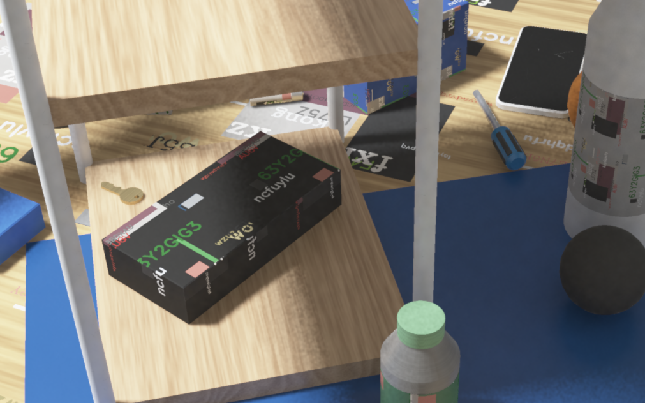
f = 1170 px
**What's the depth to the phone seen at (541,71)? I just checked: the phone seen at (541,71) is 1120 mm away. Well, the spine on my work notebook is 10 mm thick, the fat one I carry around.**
1120 mm

